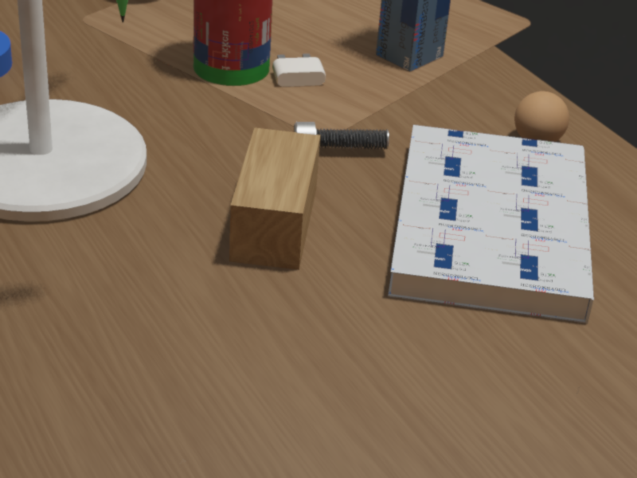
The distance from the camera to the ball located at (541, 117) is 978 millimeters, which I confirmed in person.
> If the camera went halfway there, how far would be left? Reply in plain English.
It works out to 489 millimeters.
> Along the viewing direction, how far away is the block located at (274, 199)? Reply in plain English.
838 millimeters.
